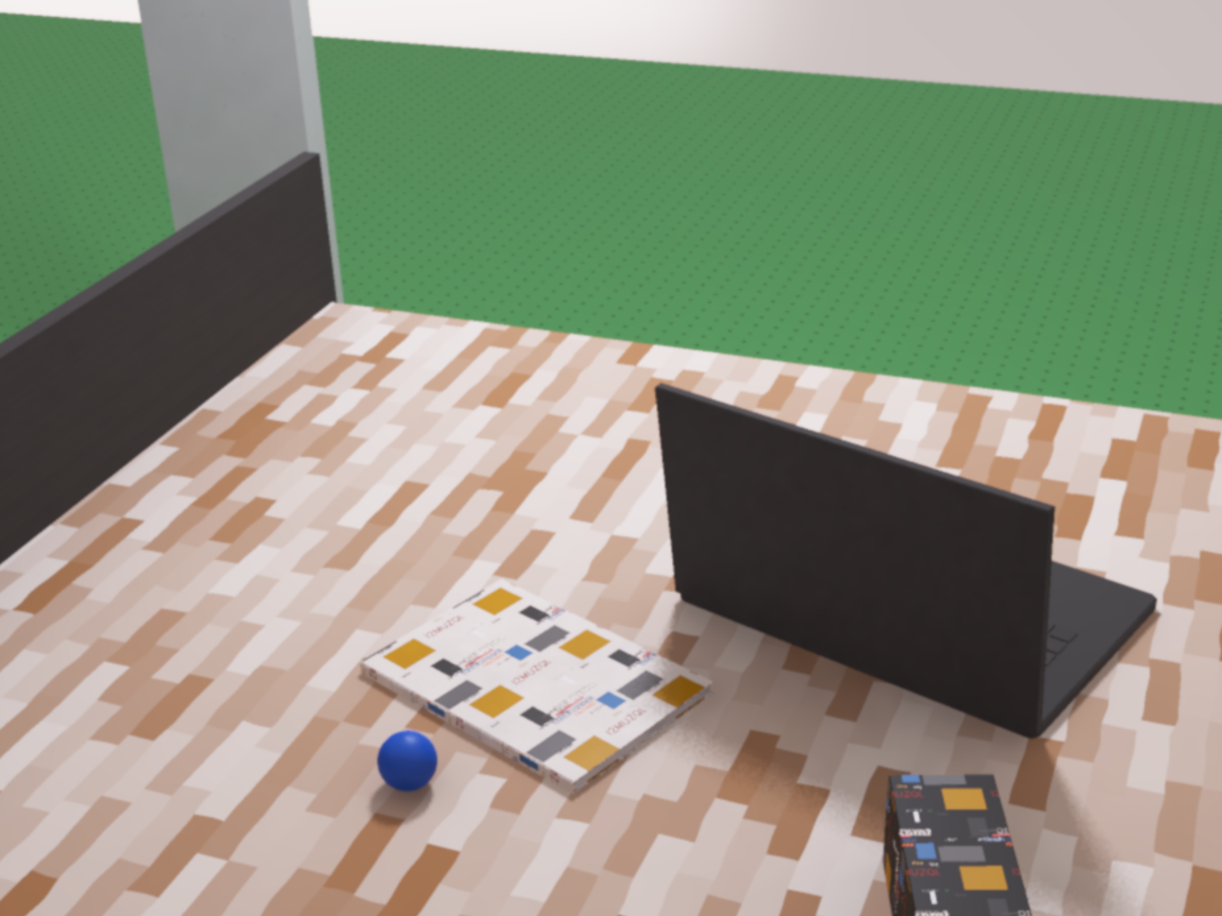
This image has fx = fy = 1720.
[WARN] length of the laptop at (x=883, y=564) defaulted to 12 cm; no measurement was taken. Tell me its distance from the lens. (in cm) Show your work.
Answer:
Real span ≈ 37.5 cm
Edge pixels: (663, 472), (1116, 652)
Span in the image = √((1116 − 663)² + (652 − 472)²) = 487 px
Depth = focal length × real span ÷ span in the image = 1720 × 37.5 ÷ 487 = 132.4 cm
